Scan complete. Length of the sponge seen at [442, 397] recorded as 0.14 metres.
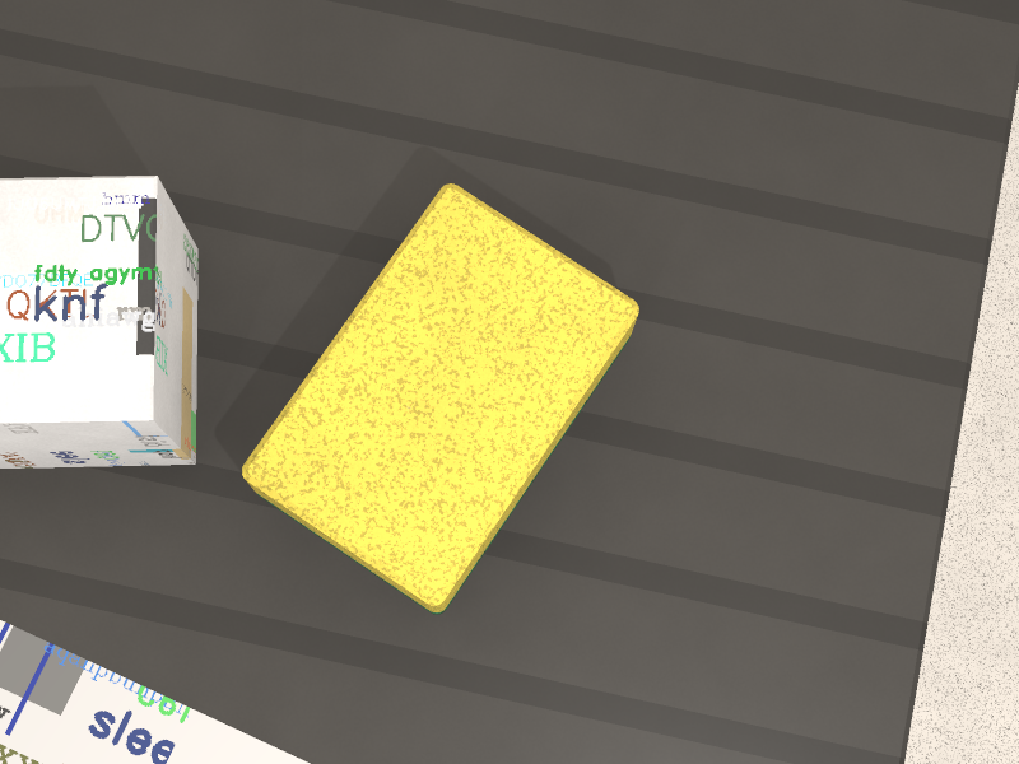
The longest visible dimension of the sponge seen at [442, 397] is 0.14 metres.
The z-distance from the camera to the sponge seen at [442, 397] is 0.67 metres.
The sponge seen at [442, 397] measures 0.09 metres across.
